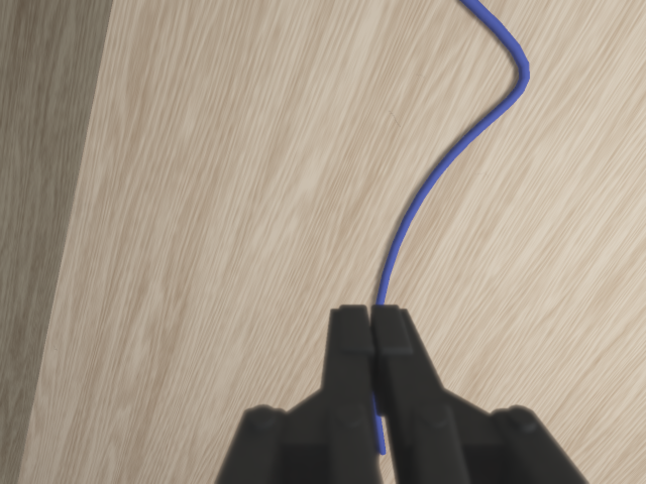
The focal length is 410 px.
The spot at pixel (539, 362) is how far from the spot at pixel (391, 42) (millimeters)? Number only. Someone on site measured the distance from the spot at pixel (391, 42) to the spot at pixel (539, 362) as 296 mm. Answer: 296
